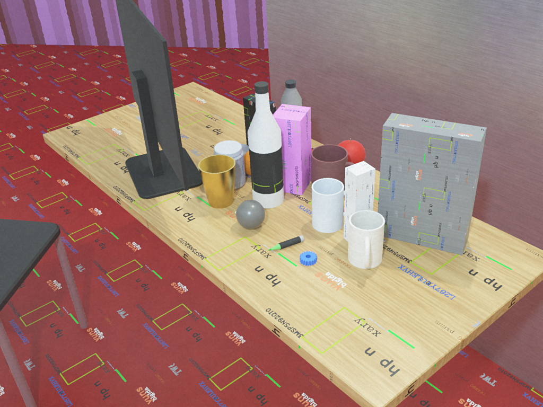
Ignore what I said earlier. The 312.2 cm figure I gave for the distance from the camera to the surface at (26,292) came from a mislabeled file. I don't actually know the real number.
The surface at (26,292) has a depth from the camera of 243.5 cm.
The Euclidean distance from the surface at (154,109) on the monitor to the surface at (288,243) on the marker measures 46.7 cm.
